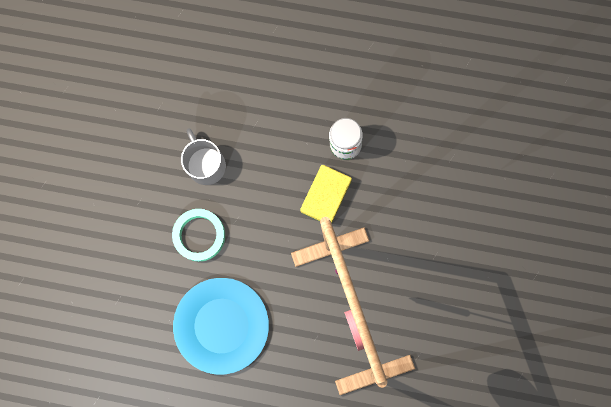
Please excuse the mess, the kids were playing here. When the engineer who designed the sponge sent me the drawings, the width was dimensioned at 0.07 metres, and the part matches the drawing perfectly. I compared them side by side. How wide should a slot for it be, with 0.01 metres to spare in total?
0.08 metres.
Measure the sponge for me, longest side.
Approx. 0.11 metres.
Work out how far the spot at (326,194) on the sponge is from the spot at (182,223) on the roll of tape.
Approx. 0.31 metres.
